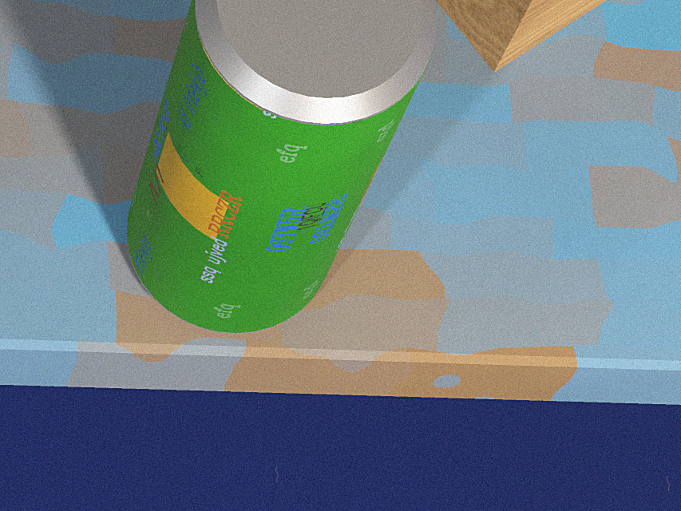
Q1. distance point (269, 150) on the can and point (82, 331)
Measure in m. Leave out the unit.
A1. 0.116

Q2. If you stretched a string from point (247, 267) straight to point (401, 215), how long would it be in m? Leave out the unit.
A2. 0.078

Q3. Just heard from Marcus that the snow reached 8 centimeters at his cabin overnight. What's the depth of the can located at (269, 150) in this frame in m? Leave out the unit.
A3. 0.627

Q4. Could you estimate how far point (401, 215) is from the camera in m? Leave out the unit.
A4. 0.753

